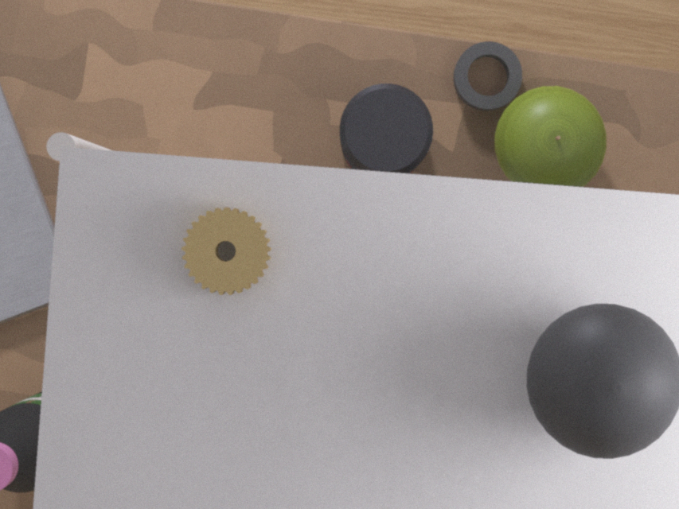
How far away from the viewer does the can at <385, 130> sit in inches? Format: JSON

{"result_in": 42.9}

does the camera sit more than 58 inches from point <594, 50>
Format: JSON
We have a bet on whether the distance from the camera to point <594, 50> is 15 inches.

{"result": true}

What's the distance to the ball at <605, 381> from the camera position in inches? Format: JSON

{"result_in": 25.1}

